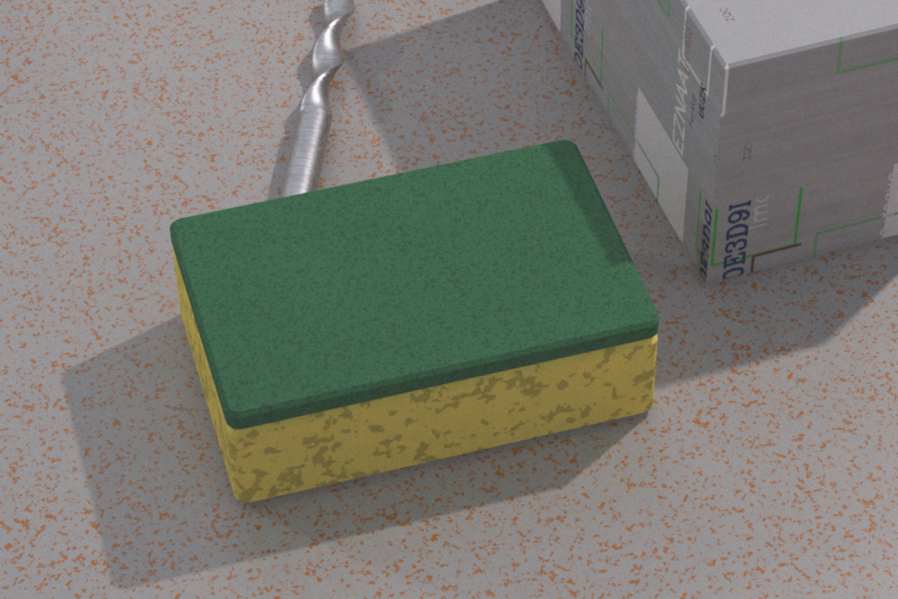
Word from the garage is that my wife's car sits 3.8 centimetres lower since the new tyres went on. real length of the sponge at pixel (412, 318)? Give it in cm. 10.9 centimetres
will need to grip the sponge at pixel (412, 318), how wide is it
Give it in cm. 7.4 centimetres
